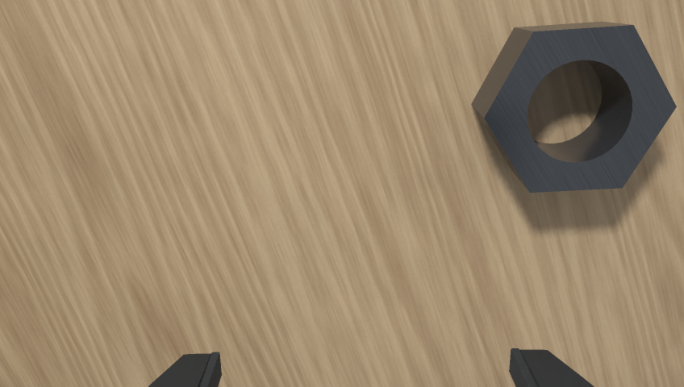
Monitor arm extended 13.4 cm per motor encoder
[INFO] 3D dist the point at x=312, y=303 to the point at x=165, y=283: 4.5 cm
